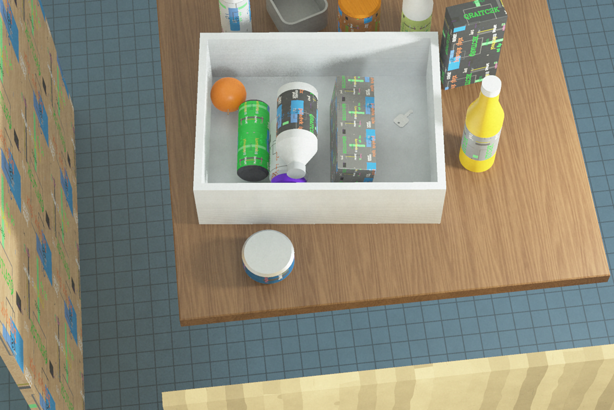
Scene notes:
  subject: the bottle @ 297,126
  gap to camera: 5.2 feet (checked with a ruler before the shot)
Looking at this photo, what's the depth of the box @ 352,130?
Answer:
The z-distance from the camera to the box @ 352,130 is 5.3 feet.
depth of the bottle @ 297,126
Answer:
The range from the camera to the bottle @ 297,126 is 5.2 feet.
